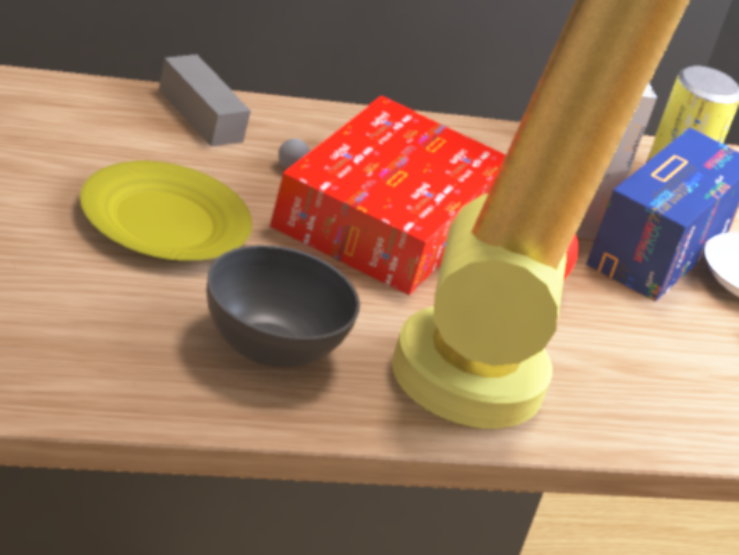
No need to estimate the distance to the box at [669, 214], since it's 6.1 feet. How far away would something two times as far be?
12.2 feet
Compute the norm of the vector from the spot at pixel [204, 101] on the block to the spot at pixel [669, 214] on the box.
1.5 feet
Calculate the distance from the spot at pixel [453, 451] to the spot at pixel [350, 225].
0.9 feet
